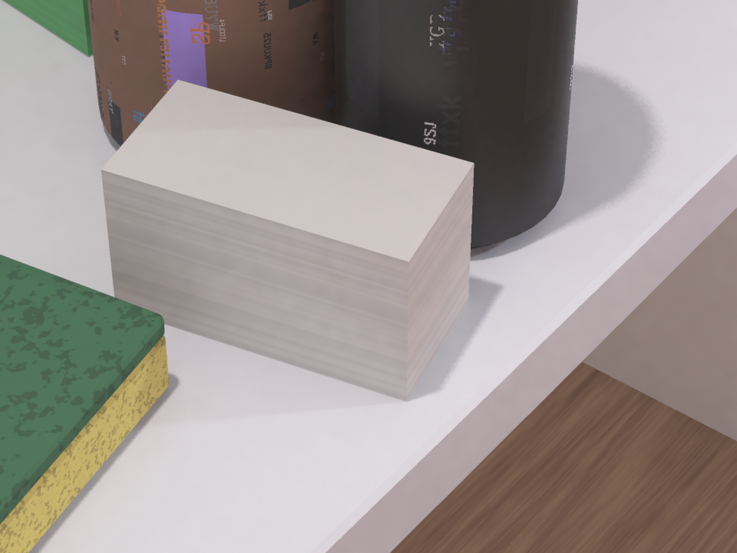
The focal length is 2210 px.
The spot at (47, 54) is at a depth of 72.2 cm.
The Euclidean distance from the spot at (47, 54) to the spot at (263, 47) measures 11.4 cm.
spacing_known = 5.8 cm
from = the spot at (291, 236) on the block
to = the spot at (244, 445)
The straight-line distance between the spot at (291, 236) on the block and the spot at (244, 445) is 5.8 cm.
